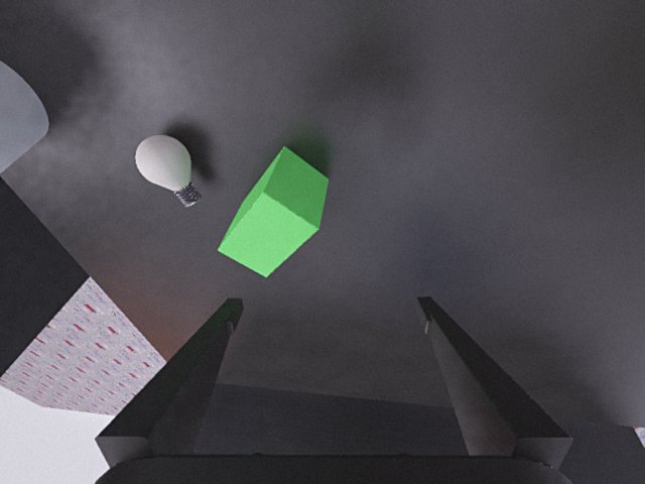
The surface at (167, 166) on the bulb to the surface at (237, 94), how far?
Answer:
61 mm
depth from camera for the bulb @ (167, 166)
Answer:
184 mm
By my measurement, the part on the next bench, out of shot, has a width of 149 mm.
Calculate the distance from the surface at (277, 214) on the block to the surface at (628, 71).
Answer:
188 mm
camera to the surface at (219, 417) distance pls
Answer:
558 mm
